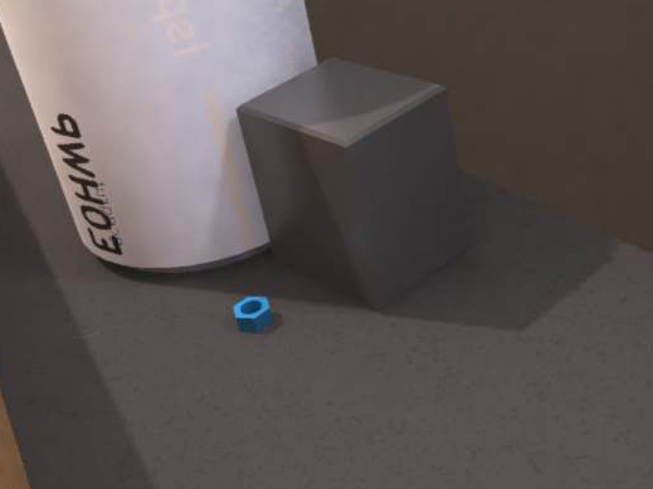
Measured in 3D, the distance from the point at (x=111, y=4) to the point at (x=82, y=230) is 0.09 metres.
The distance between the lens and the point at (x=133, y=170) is 0.28 metres.
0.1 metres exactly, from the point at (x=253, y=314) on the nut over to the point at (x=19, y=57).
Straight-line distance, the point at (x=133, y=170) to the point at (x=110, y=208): 0.02 metres.
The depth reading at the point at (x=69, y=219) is 0.36 metres.
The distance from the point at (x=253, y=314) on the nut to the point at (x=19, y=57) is 0.1 metres.
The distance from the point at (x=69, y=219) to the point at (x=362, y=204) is 0.14 metres.
